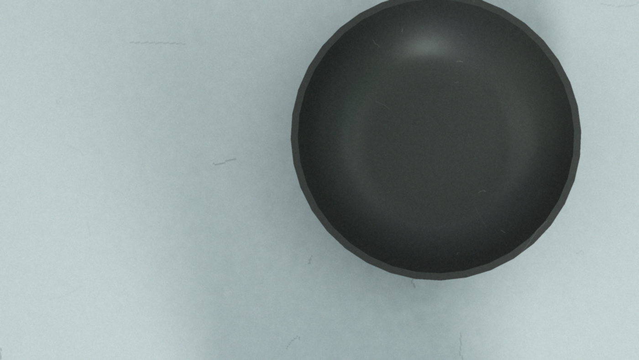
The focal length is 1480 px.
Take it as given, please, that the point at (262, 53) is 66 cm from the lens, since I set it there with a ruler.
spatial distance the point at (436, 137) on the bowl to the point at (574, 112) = 6 cm
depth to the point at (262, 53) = 66 cm
